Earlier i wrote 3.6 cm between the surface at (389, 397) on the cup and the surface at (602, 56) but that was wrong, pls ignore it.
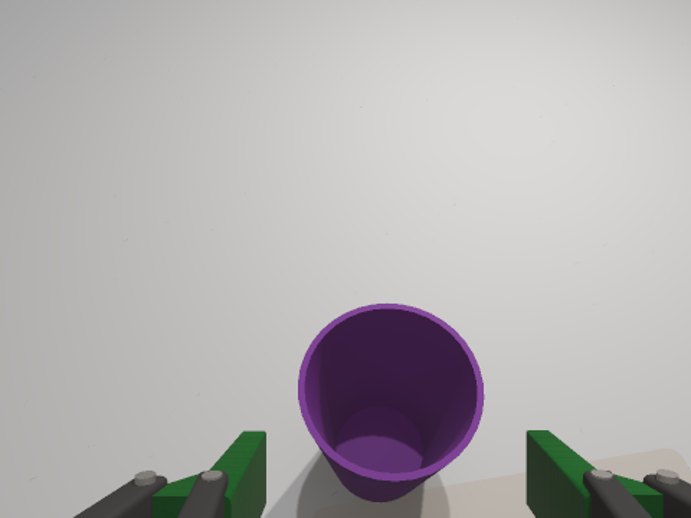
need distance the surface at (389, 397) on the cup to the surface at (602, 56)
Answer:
approx. 46.2 cm
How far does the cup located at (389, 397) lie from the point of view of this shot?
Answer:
approx. 32.4 cm
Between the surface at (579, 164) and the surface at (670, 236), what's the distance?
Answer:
approx. 9.8 cm
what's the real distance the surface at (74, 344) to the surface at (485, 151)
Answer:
approx. 36.3 cm
